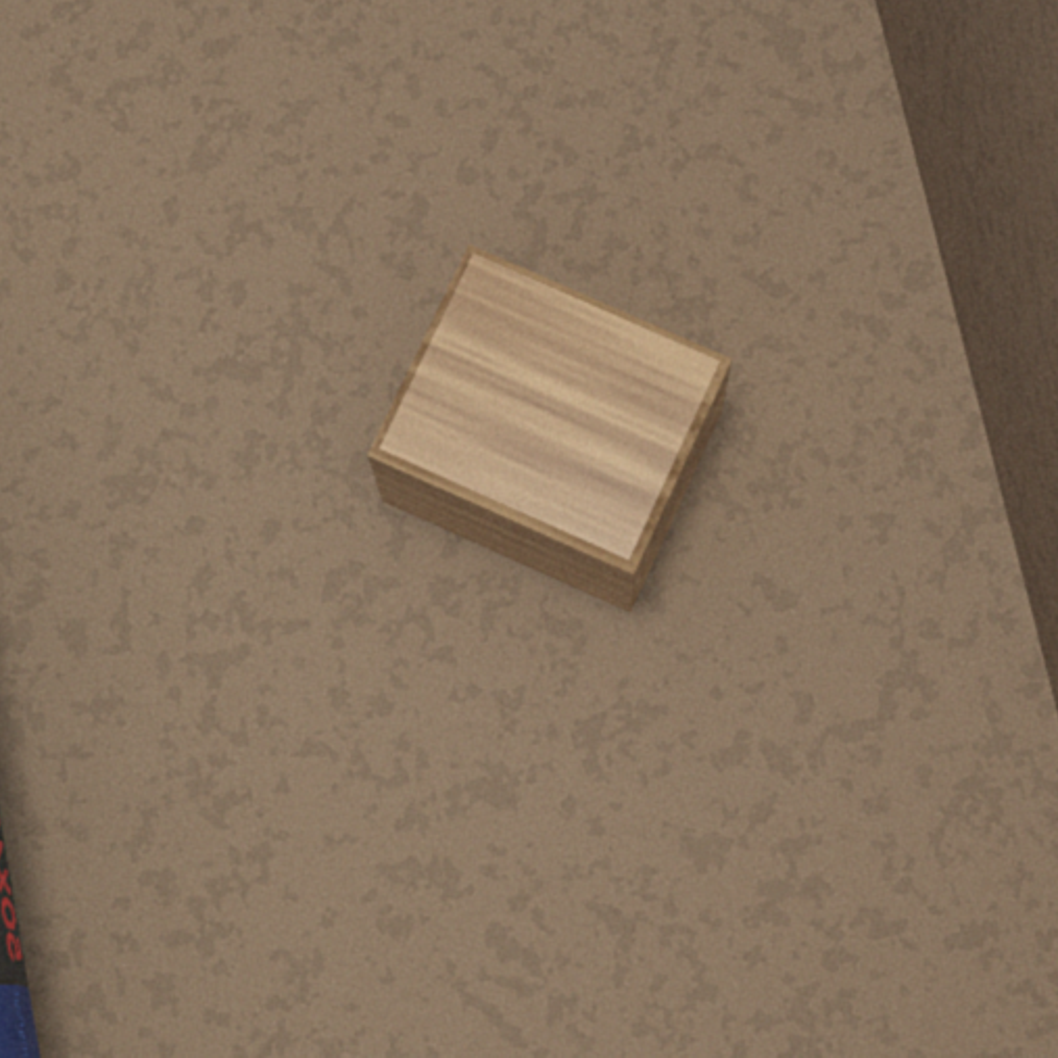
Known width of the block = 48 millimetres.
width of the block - 48 millimetres
